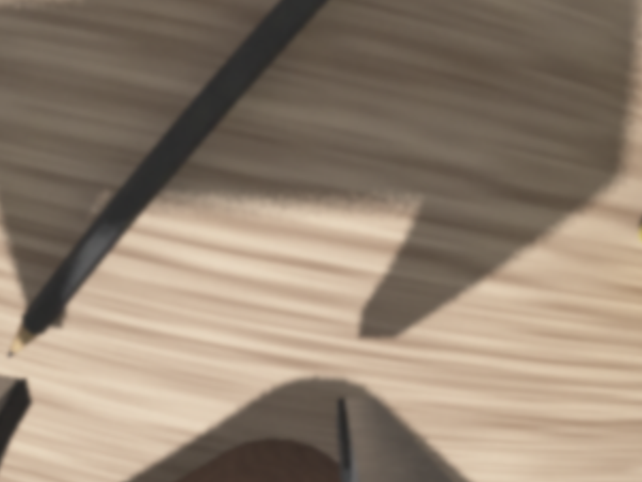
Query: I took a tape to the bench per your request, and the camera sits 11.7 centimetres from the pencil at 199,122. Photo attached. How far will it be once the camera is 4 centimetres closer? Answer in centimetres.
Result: 7.7 centimetres
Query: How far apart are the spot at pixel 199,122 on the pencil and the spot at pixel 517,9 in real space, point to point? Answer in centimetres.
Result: 6.7 centimetres
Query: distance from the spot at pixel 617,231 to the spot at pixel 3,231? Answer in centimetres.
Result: 14.2 centimetres
